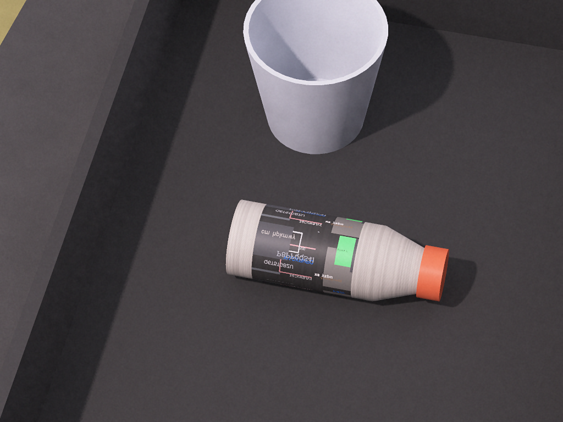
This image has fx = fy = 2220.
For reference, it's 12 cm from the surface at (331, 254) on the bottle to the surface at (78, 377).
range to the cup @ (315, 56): 103 cm
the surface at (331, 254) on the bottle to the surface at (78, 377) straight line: 12 cm
